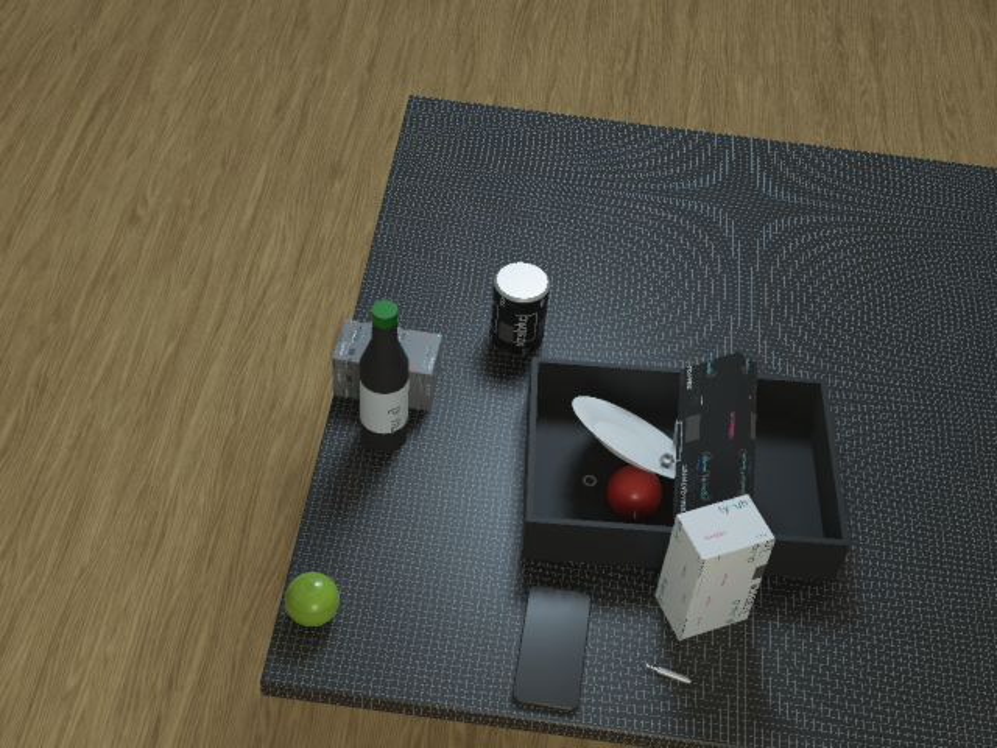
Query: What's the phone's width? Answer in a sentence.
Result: For the phone, the width is 0.07 meters.
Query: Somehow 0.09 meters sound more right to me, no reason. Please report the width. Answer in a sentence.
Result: The true width of the phone is 0.07 meters.
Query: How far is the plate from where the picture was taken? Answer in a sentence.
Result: The range from the camera to the plate is 1.82 meters.
